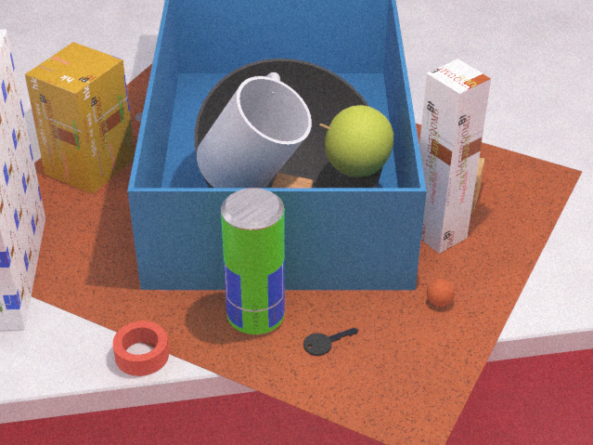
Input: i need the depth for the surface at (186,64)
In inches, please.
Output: 48.6
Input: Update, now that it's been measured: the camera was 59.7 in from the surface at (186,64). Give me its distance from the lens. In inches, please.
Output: 59.7
